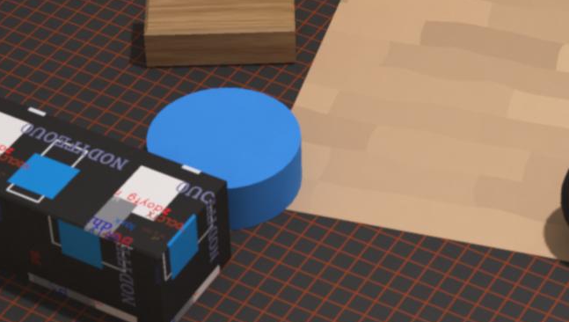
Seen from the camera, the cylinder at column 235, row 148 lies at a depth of 710 mm.
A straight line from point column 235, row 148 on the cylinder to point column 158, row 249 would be 78 mm long.
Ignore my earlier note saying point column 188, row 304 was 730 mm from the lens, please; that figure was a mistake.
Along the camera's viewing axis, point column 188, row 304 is 676 mm out.
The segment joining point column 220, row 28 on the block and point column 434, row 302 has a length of 160 mm.
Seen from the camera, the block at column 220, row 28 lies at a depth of 769 mm.
